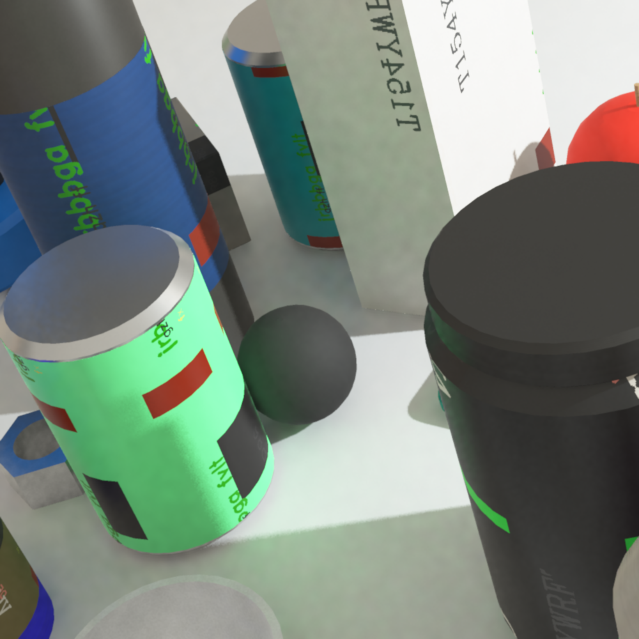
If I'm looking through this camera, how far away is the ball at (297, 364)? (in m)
The z-distance from the camera to the ball at (297, 364) is 0.5 m.
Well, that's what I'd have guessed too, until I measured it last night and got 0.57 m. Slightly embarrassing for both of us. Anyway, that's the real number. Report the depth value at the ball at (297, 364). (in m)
The scene depth at the ball at (297, 364) is 0.57 m.
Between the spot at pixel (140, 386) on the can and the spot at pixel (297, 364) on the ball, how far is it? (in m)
Straight-line distance, the spot at pixel (297, 364) on the ball to the spot at pixel (140, 386) on the can: 0.092 m.
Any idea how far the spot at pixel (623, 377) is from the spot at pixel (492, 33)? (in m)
The vector from the spot at pixel (623, 377) to the spot at pixel (492, 33) has a length of 0.281 m.
